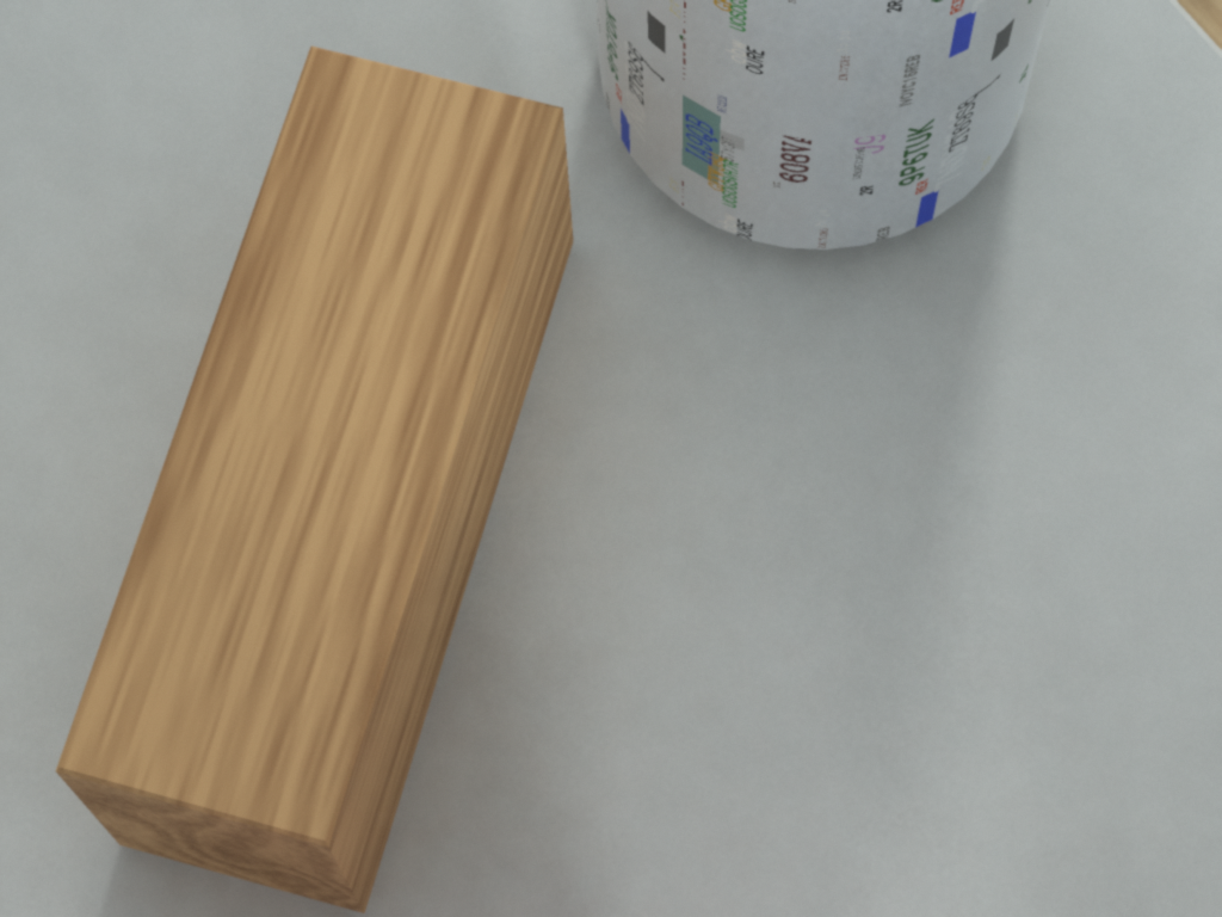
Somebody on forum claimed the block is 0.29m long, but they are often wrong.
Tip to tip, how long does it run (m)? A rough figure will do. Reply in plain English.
The true length of the block, not its pixel size, is 0.13m.
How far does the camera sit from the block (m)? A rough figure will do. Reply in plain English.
The camera is separated from the block by 0.43m.
